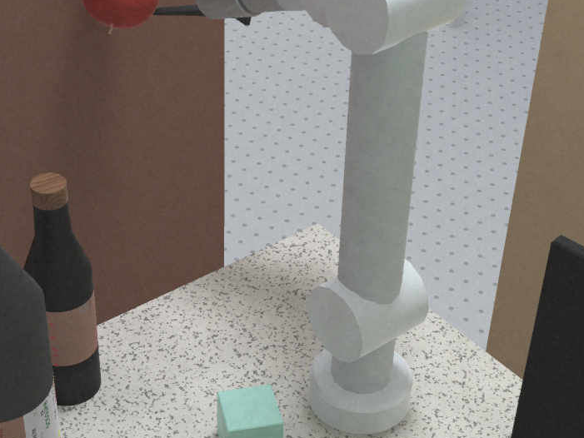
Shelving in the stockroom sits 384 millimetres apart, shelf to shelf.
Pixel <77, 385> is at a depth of 1127 millimetres.
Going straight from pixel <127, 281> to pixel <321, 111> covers 1516 millimetres.
